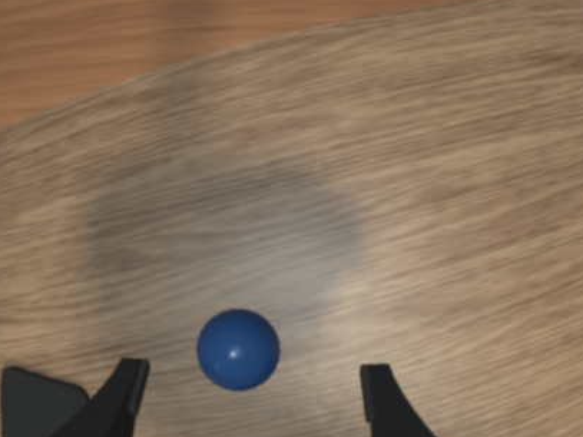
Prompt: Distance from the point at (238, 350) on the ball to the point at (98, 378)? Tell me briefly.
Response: Just about 11 centimetres.

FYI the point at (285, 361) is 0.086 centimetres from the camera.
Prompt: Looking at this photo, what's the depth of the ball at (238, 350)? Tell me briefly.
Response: The camera is 19.7 centimetres from the ball at (238, 350).

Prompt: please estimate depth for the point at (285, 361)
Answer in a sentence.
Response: It looks closer to 23.6 centimetres, so I'd double-check that 0.086 centimetres.

